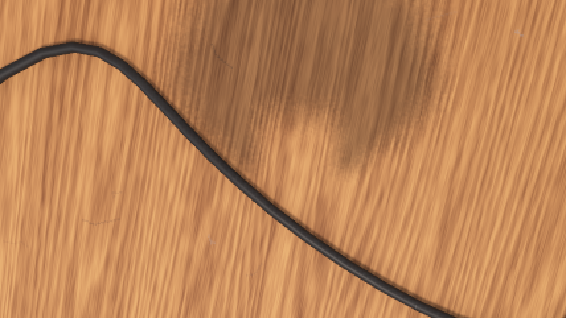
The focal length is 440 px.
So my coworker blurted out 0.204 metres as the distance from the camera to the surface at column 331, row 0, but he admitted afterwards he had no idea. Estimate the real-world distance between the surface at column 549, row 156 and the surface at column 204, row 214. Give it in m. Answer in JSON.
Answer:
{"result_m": 0.147}
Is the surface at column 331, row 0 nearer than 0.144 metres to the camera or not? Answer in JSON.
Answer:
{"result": false}
